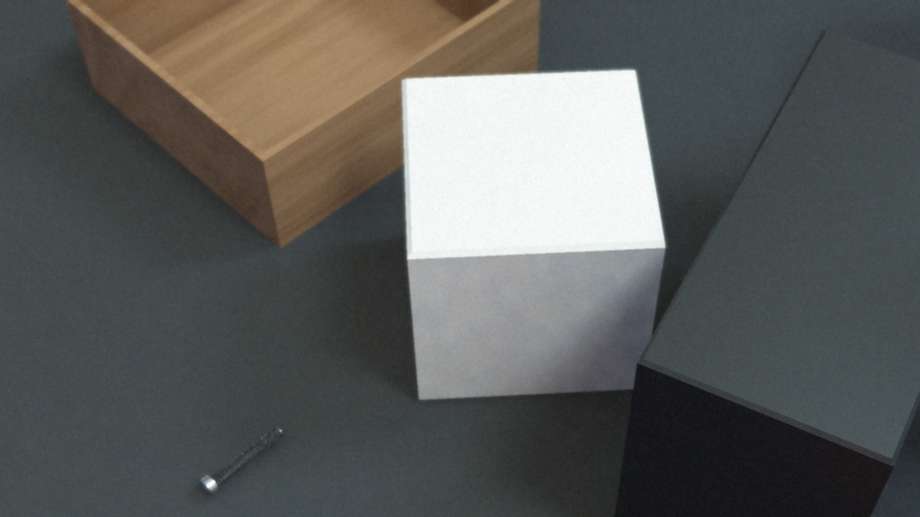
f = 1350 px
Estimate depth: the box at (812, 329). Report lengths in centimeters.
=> 24.2
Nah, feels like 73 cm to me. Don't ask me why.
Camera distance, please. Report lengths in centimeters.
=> 24.2
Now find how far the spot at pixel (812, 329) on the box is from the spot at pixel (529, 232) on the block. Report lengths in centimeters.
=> 6.6
